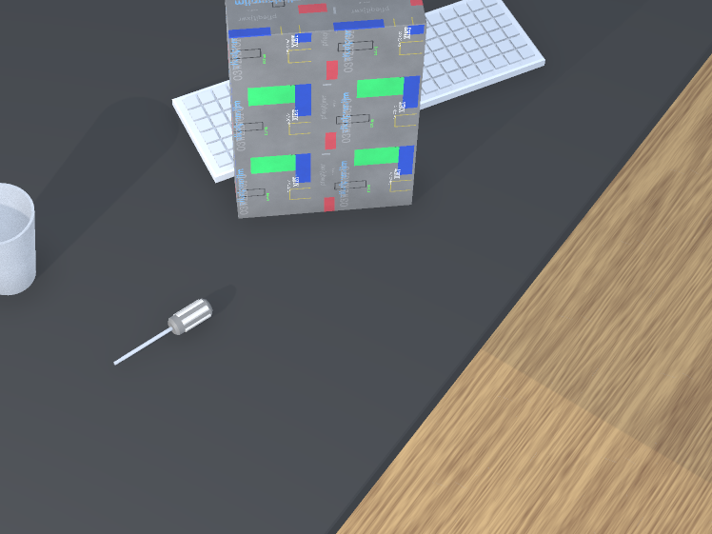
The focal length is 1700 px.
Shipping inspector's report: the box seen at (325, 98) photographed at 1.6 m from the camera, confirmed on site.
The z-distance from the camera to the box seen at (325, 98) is 1.6 m.
